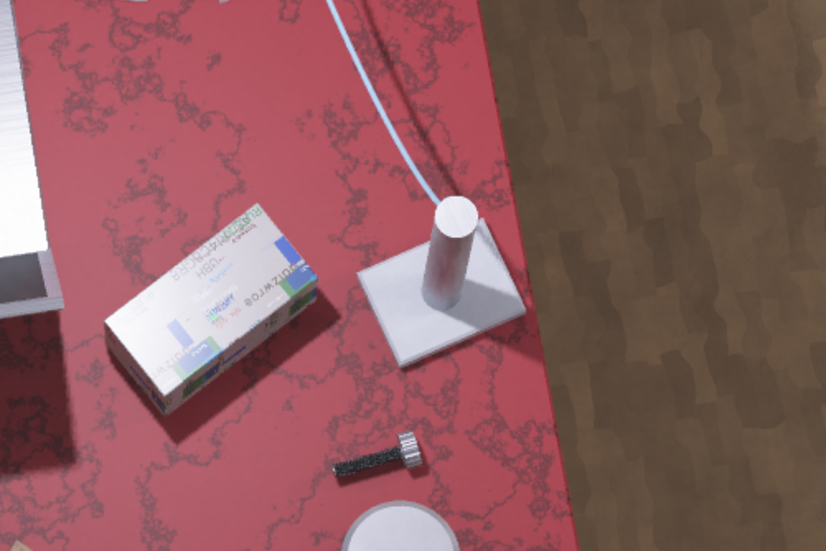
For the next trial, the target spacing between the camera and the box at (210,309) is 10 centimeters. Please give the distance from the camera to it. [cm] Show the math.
Real size ≈ 13.0 cm
Edge pixels: (130, 372), (293, 246)
Apparent size = √((293 - 130)² + (372 - 246)²) = 206 px
Focal length ≈ 6180 px
Distance = focal length × real size / apparent size = 6180 × 13.0 / 206 = 390.0 cm
